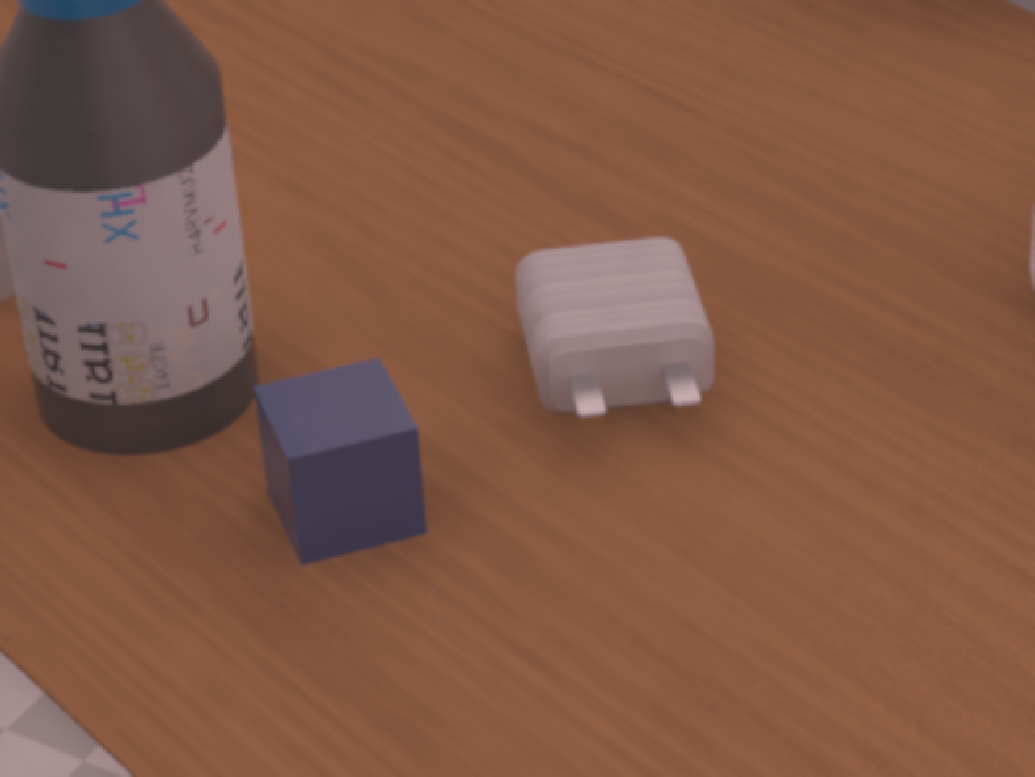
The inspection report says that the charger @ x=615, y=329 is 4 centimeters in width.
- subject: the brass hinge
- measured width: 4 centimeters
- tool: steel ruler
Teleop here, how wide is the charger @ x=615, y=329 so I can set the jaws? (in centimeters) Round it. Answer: 4
